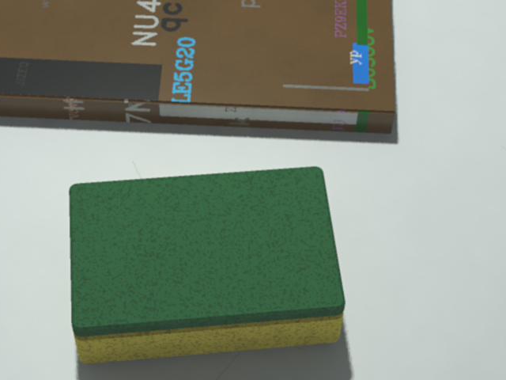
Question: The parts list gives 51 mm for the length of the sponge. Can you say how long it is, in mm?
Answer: 51 mm

